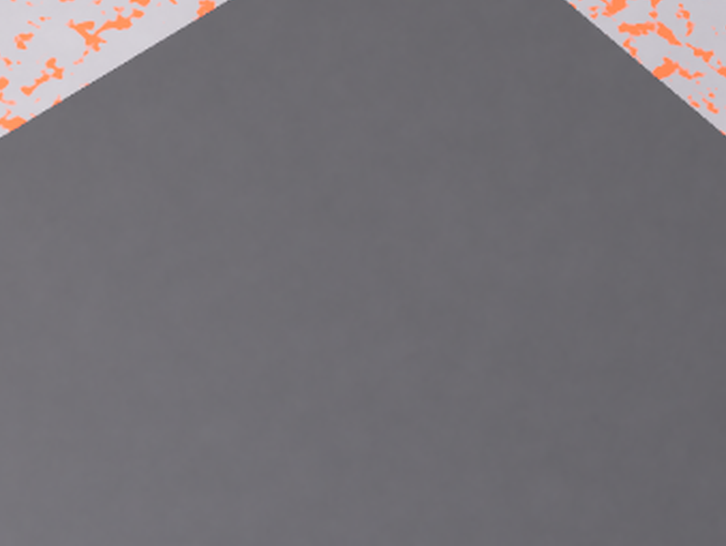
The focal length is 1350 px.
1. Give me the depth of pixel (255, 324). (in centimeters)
Roughly 33.5 centimetres
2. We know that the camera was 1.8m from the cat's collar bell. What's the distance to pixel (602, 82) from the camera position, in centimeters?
Roughly 40 centimetres
